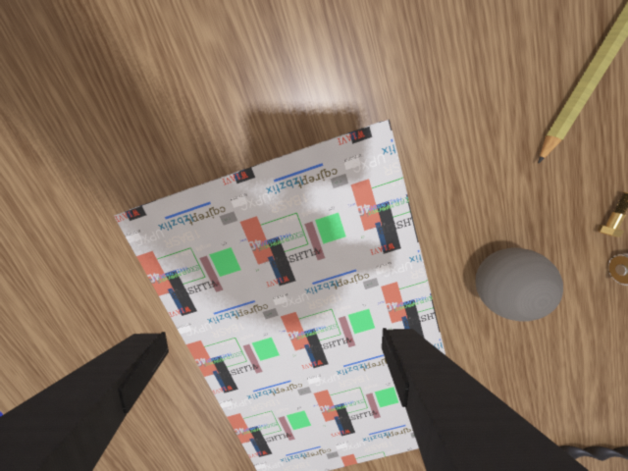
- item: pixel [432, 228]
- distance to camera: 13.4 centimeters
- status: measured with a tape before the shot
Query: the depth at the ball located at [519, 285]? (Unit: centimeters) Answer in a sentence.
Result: The ball located at [519, 285] has a depth from the camera of 11.3 centimeters.
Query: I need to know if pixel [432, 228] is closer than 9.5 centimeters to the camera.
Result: no
